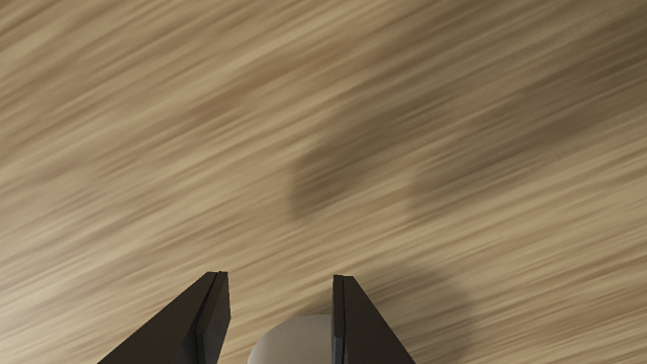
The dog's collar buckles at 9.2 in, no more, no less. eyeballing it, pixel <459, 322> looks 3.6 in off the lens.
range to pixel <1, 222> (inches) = 4.7
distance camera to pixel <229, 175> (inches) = 4.5
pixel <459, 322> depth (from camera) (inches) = 5.3
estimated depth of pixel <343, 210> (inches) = 4.7
